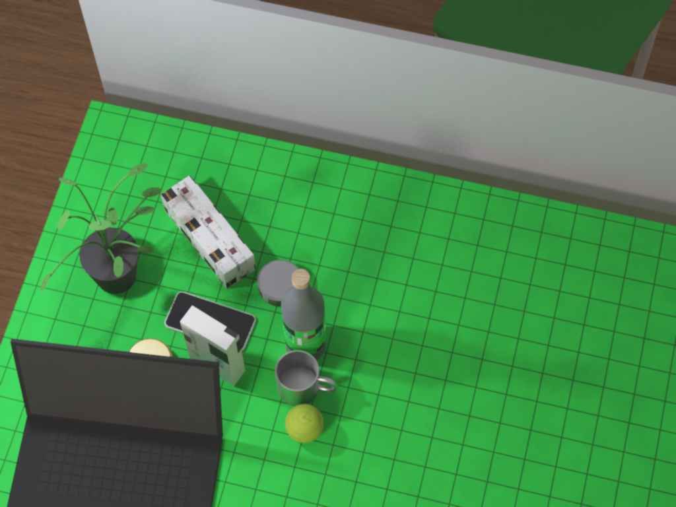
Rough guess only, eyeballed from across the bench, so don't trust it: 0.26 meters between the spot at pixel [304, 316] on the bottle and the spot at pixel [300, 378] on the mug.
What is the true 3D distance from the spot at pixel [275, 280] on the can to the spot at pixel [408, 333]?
0.27 meters.
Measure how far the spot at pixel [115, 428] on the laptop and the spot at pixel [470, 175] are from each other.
0.9 meters.
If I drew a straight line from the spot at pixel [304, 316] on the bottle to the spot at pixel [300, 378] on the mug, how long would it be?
0.2 meters.
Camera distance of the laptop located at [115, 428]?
2.78 meters.
